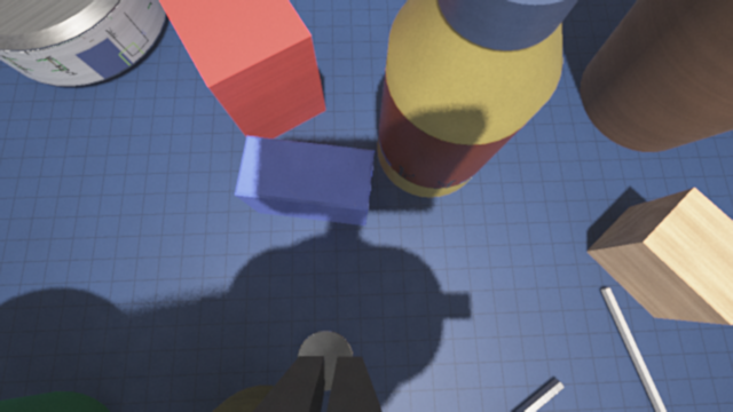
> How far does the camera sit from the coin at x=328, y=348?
149mm
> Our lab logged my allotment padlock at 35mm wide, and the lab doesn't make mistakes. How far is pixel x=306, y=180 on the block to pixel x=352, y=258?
46mm
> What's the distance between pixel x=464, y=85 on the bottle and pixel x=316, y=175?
65mm
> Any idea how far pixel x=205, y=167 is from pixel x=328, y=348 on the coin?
101mm
